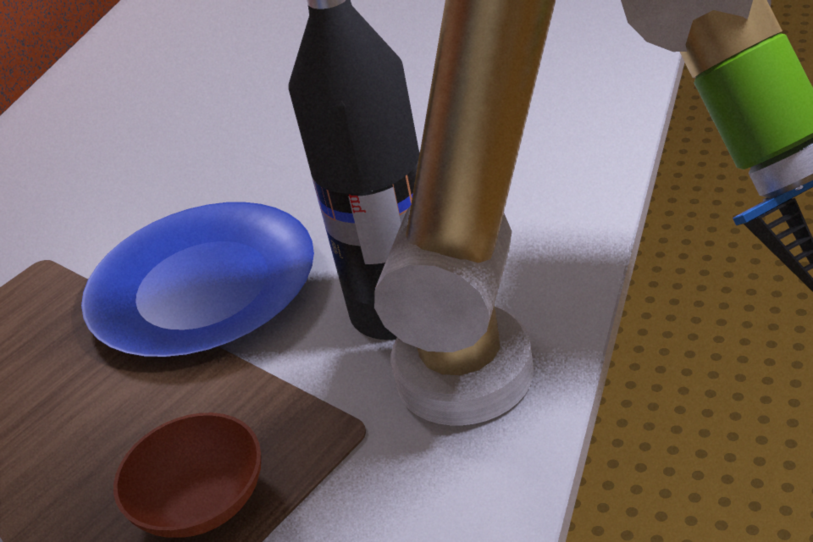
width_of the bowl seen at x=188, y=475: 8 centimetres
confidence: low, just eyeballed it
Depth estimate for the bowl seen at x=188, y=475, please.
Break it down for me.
True span ~ 11.0 cm
Opposite edges: (120, 510), (257, 441)
Span in the image = sqrt((257 - 120)**2 + (510 - 441)**2) = 153 px
Focal length ~ 1100 px
Distance = focal length * true span / span in the image = 1100 * 11.0 / 153 = 79.1 cm
